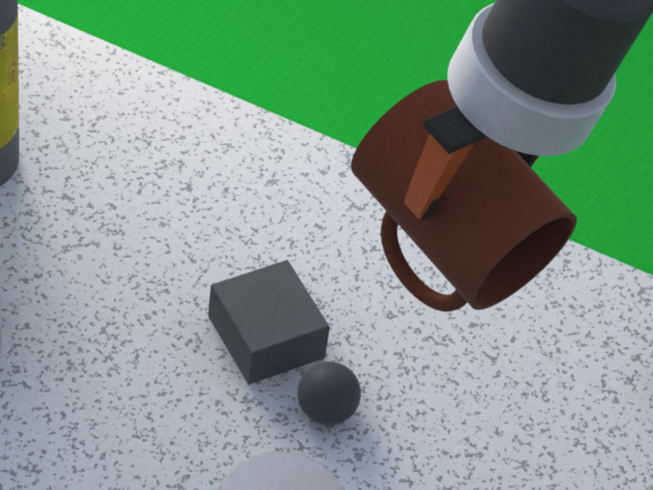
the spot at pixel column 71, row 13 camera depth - 2.664 meters
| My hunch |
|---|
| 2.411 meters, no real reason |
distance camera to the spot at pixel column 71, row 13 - 2.664 meters
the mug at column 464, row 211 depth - 1.24 meters
